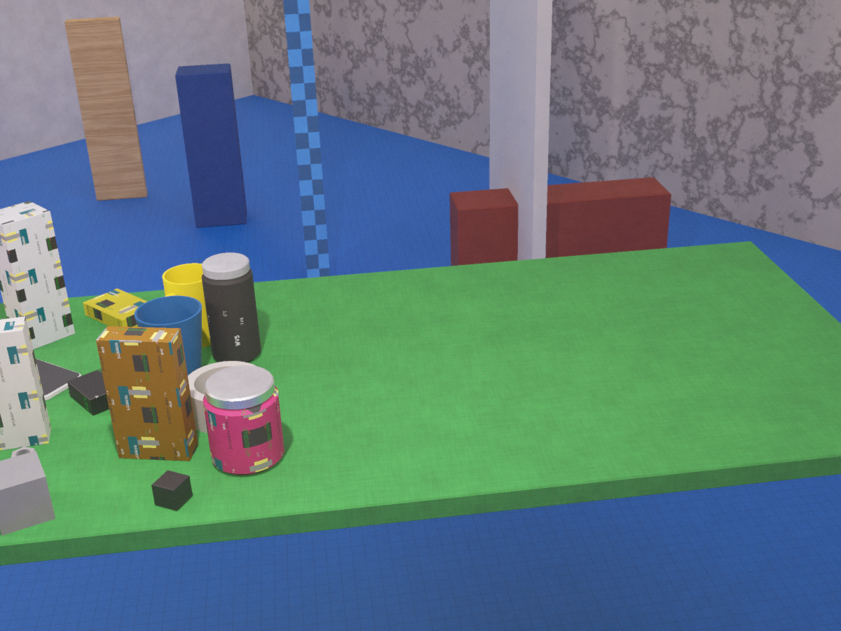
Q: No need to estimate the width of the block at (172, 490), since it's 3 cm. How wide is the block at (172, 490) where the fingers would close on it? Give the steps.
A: Real size = 3.0 cm (given)
So the width is 3.0 cm.
